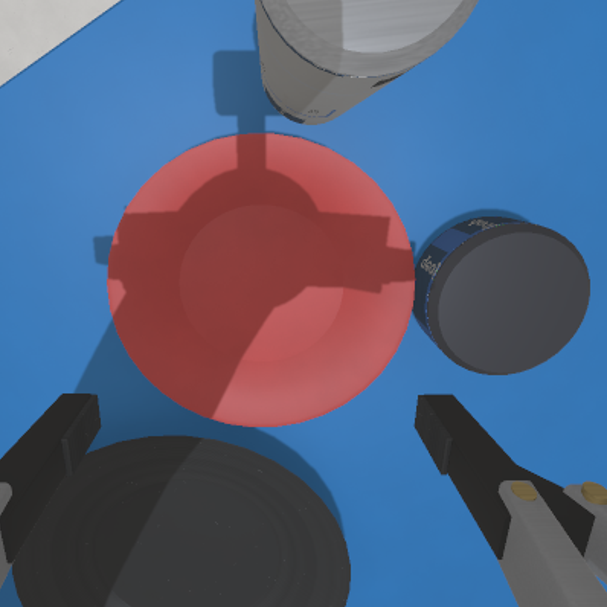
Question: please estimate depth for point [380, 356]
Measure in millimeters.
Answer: approximately 245 millimetres

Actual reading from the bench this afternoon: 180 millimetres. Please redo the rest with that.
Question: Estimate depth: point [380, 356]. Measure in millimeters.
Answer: 180 millimetres

